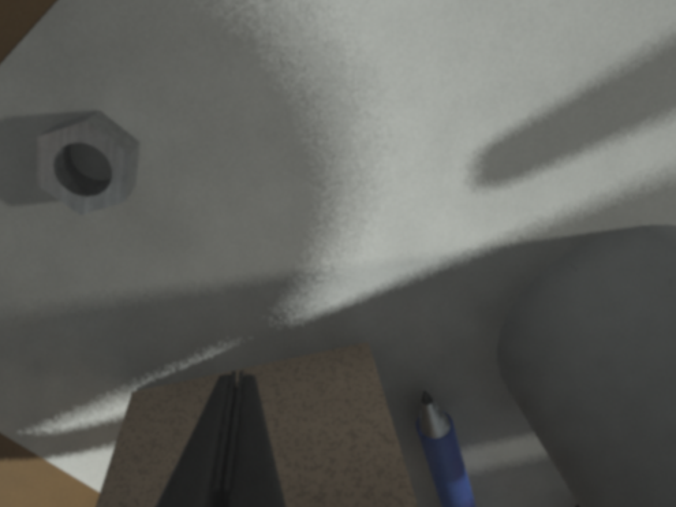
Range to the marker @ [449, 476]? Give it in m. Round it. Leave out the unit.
0.16
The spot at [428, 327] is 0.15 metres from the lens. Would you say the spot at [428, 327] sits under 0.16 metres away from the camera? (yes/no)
Yes.
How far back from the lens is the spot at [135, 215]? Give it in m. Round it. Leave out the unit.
0.12
